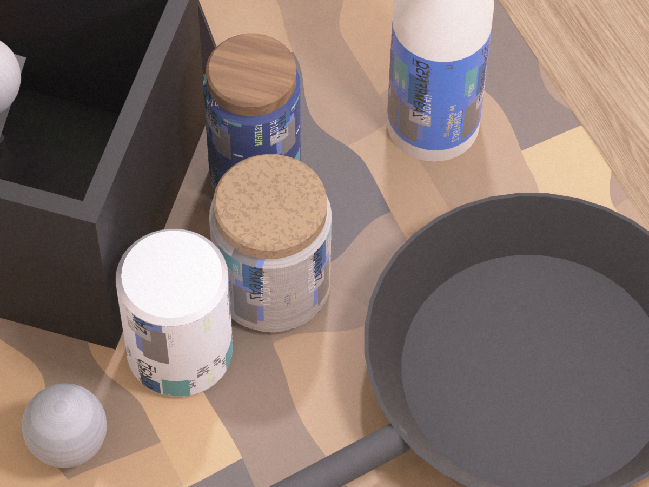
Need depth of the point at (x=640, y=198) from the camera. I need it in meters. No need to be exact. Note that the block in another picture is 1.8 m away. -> 2.7 m.
